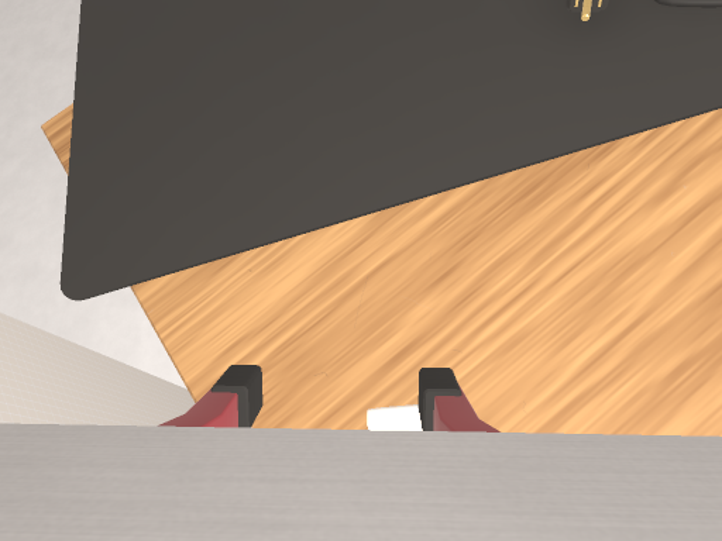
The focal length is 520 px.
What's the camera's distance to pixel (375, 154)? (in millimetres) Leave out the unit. 319
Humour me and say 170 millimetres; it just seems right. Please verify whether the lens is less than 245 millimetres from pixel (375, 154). No.
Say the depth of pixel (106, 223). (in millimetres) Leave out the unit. 344
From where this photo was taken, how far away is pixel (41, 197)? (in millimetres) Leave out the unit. 1270
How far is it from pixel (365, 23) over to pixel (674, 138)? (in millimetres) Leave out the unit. 217
